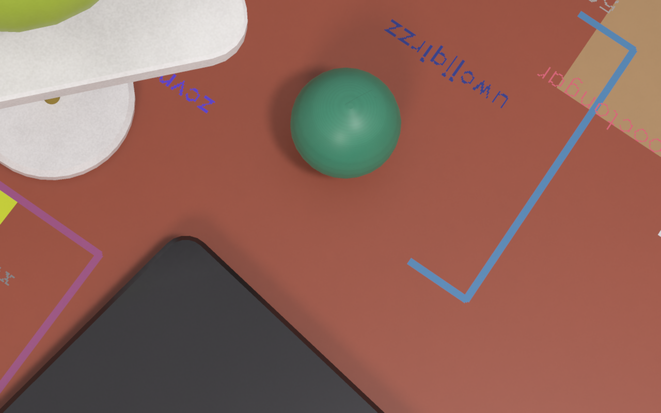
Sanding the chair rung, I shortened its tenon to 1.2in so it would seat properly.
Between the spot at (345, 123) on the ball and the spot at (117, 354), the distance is 4in.
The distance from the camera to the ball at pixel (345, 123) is 21in.
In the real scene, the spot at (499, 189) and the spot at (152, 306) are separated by 5in, point to point.
